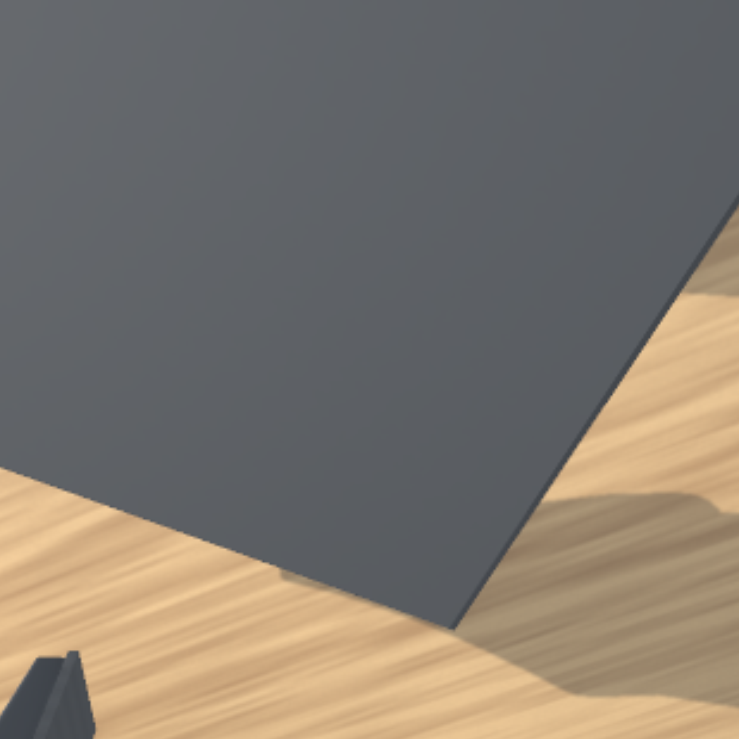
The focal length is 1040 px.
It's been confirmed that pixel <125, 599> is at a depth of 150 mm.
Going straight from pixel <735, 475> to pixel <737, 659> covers 34 mm.
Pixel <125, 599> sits 150 mm from the camera.
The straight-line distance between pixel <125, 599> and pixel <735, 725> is 95 mm.
